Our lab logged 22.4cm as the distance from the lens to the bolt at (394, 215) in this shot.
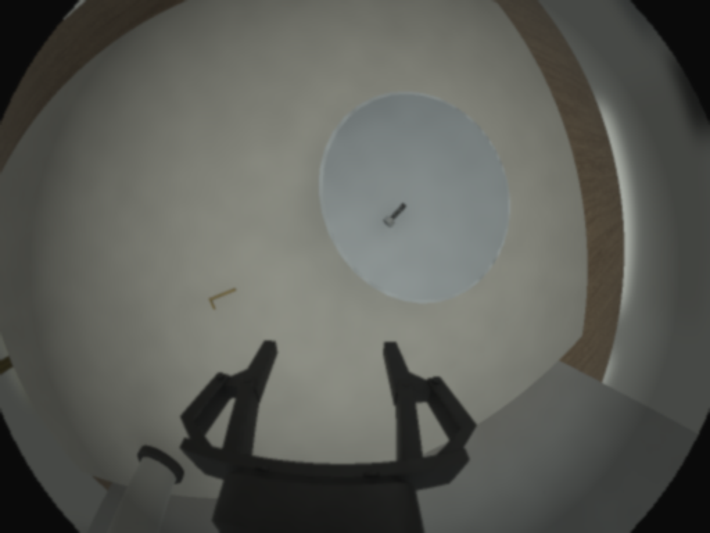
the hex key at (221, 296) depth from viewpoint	20.8cm
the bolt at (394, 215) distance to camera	22.4cm
